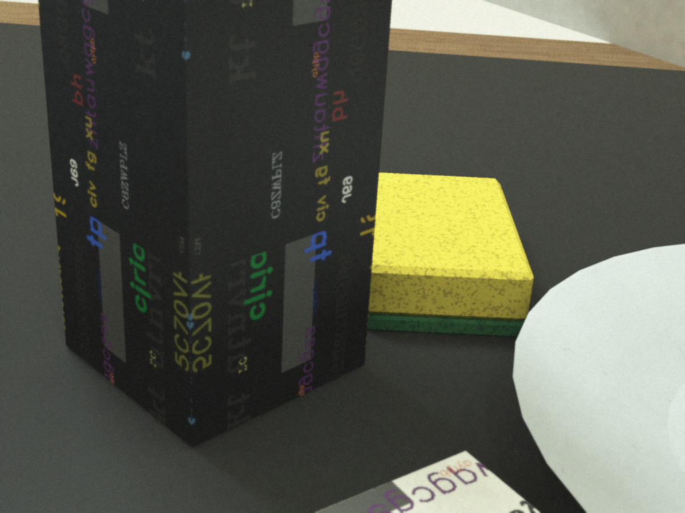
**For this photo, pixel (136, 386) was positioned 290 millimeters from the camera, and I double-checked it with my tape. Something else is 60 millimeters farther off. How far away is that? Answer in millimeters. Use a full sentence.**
It works out to 350 millimeters.

